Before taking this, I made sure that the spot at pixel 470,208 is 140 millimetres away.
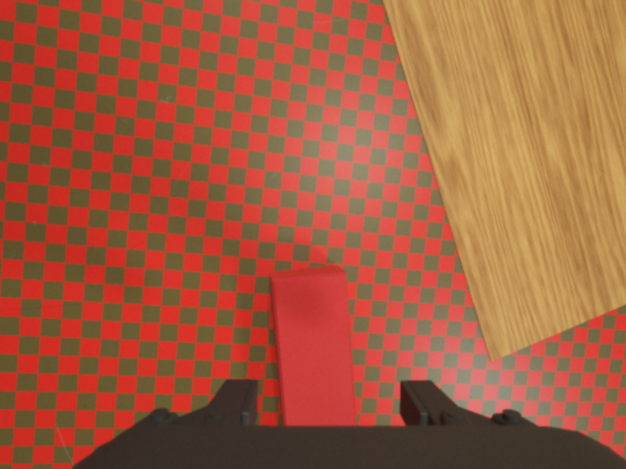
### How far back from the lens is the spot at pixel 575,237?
147 millimetres.

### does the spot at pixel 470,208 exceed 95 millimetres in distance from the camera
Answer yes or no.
Yes.

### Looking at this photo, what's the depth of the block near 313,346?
119 millimetres.

